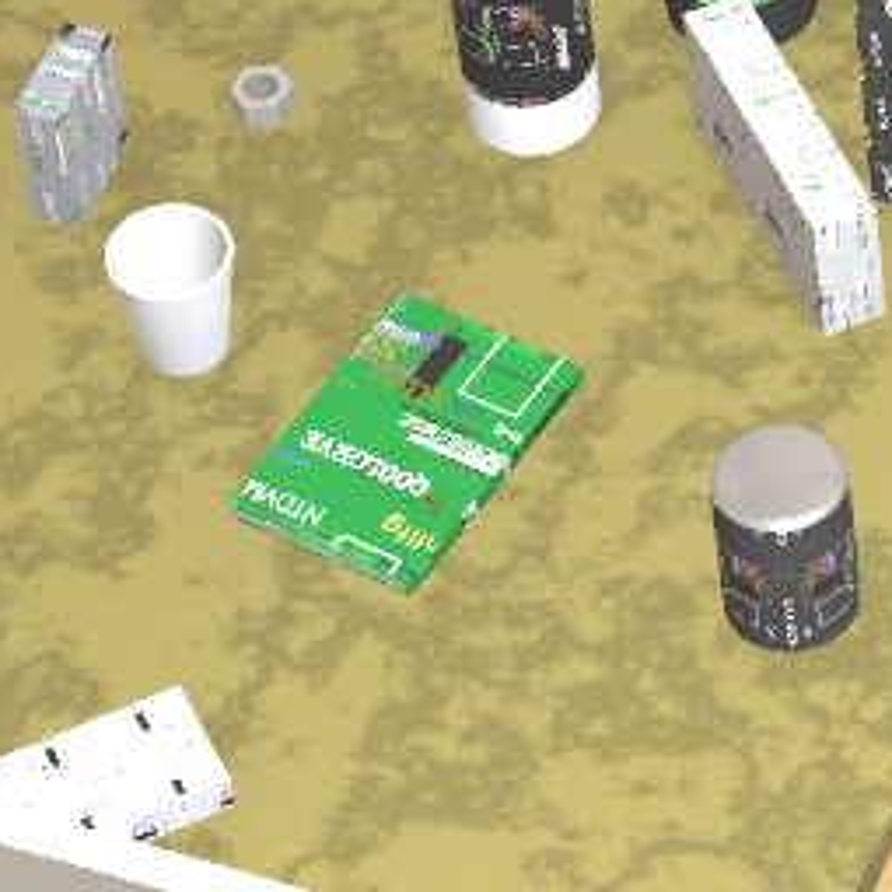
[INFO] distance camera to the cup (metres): 4.91
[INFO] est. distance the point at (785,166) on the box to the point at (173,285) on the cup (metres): 0.35
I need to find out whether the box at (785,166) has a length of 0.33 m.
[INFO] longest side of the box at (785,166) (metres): 0.2
